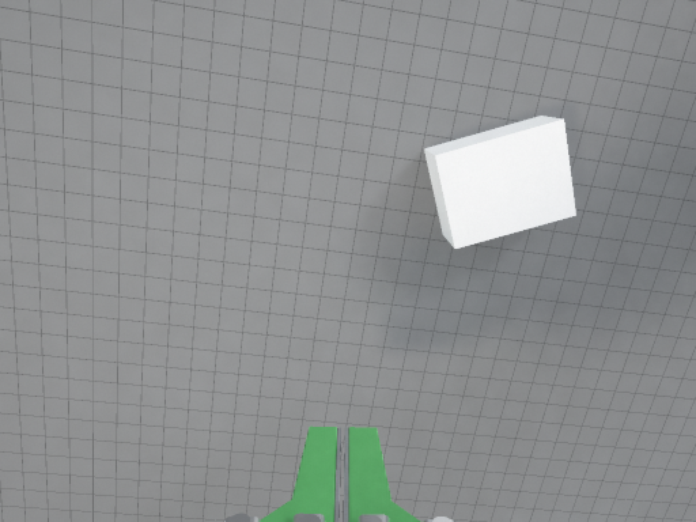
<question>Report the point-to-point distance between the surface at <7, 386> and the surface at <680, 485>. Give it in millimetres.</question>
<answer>Around 280 millimeters.</answer>
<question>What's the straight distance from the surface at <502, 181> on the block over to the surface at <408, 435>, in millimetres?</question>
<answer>Around 110 millimeters.</answer>
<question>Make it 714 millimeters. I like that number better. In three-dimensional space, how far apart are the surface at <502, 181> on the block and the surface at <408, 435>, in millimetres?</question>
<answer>Around 110 millimeters.</answer>
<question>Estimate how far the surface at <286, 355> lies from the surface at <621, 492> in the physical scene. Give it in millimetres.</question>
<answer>Around 161 millimeters.</answer>
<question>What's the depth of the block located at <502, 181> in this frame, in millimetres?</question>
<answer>Around 164 millimeters.</answer>
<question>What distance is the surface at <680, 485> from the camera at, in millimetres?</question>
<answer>Around 231 millimeters.</answer>
